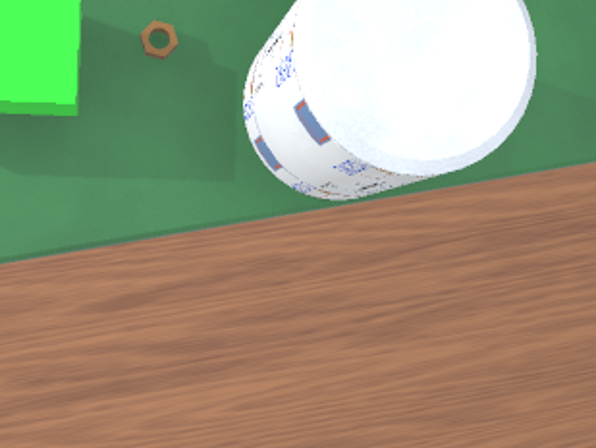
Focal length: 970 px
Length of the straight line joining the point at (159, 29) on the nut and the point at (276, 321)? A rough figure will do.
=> 35 inches
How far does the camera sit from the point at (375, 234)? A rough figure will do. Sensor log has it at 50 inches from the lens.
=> 50 inches
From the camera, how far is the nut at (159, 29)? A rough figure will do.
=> 15 inches
